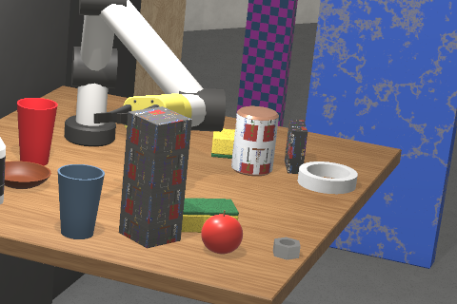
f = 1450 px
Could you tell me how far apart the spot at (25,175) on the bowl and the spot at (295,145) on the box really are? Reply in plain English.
1.6 ft
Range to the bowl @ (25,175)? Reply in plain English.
Its depth is about 8.2 ft.
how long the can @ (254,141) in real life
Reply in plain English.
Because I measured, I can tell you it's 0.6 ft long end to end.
According to the information above, 0.6 ft.
